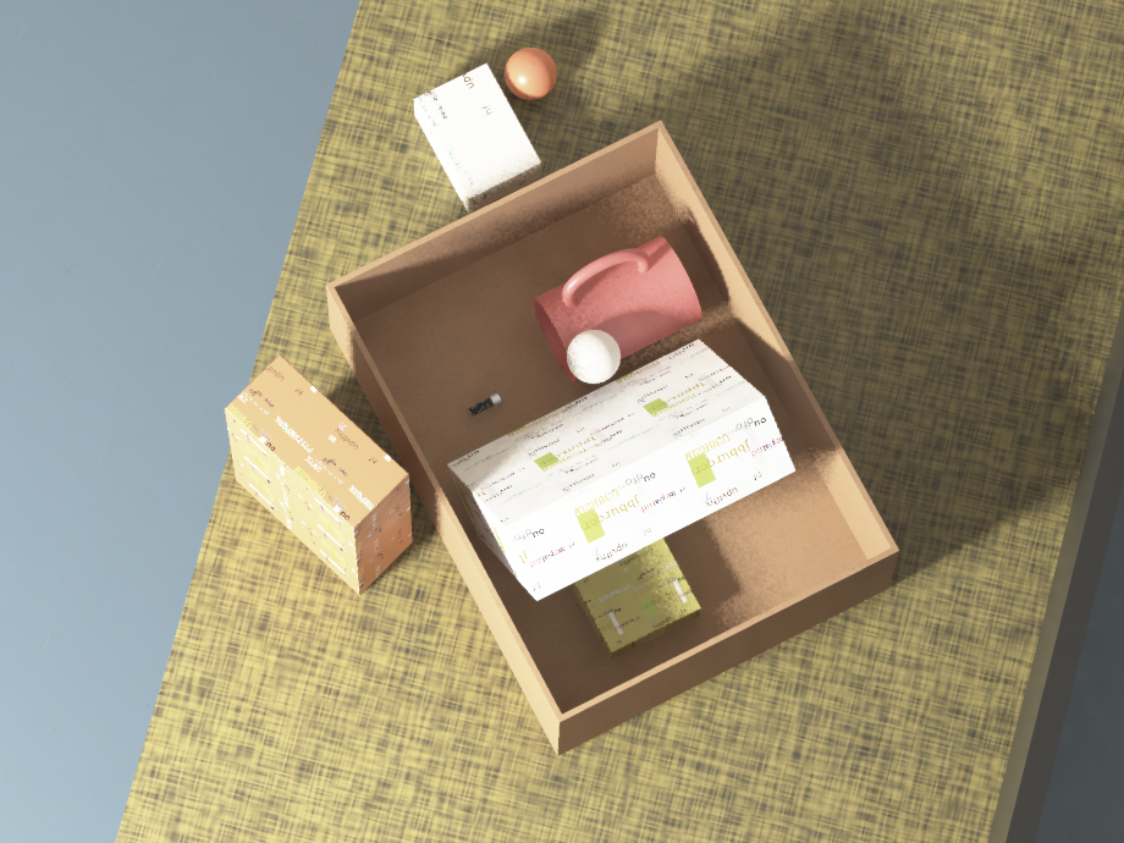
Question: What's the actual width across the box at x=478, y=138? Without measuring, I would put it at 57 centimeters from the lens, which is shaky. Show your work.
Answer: Depth ≈ 474.2 cm
Opposite edges: (439, 159), (516, 117)
Size in the image = √((516 - 439)² + (159 - 117)²) = 88 px
Focal length ≈ 5840 px
Physical size = depth · size in the image / focal length = 474.2 · 88 / 5840 = 7.1 cm
